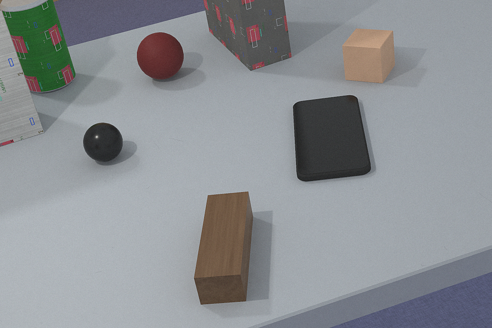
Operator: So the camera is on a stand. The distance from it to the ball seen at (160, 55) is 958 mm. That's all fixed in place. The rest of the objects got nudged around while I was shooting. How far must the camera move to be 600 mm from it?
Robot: 358 mm
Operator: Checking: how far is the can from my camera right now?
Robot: 976 mm
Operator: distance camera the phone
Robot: 803 mm
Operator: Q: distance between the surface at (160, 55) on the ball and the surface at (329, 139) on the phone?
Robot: 270 mm
